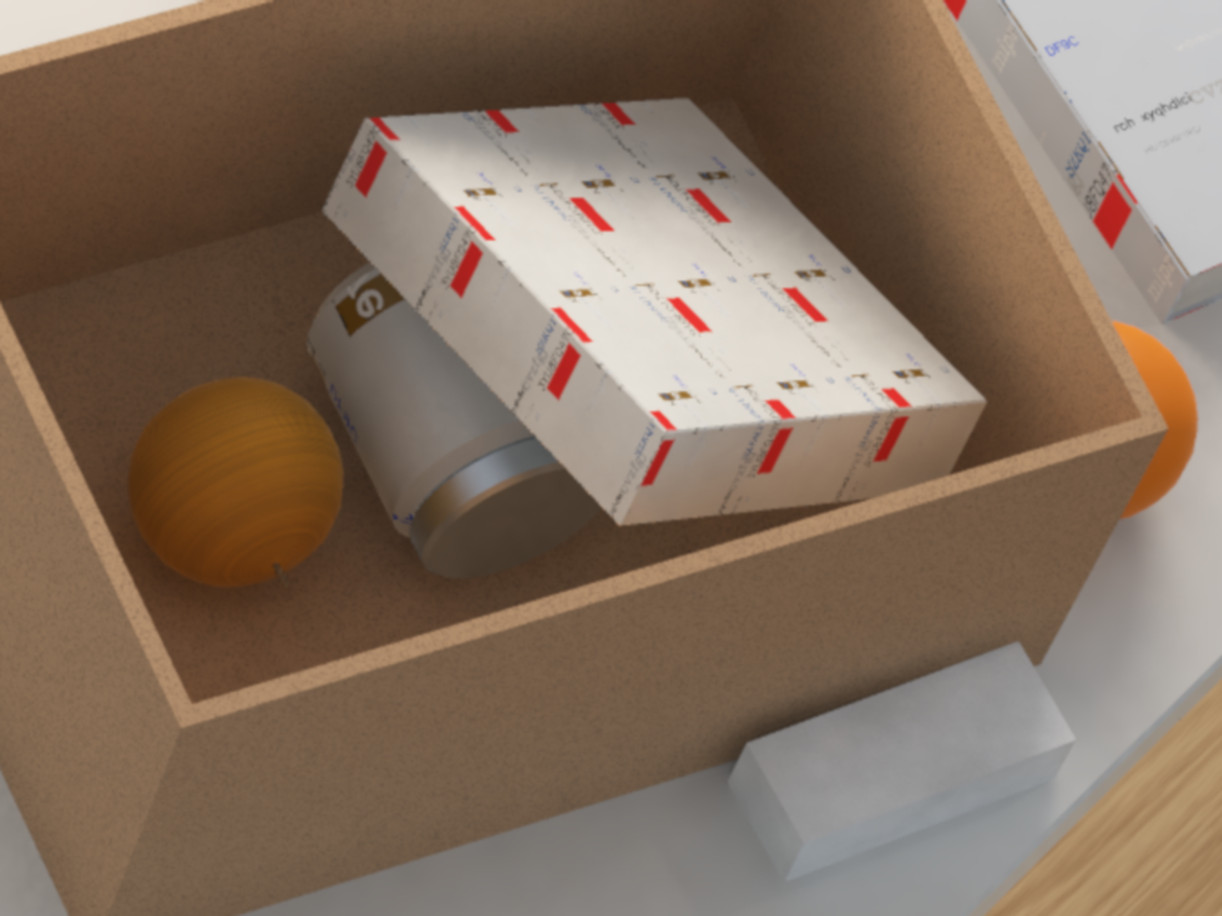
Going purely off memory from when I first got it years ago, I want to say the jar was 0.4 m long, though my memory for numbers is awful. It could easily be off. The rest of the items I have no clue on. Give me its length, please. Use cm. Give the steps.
Depth: about 336.8 cm
Edges: (313, 324), (533, 557)
Size in pixels = sqrt((533 - 313)^2 + (557 - 324)^2) = 320 px
Focal length: about 9480 px
Real size = depth * size in pixels / focal length = 336.8 * 320 / 9480 = 11.4 cm
